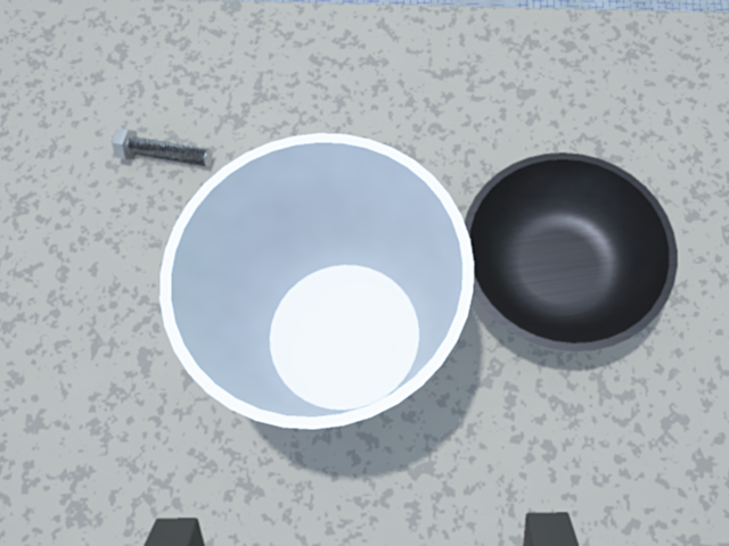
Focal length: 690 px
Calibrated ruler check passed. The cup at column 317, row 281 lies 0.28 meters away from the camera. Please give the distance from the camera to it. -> 0.28 meters.
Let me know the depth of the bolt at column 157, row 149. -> 0.302 meters.
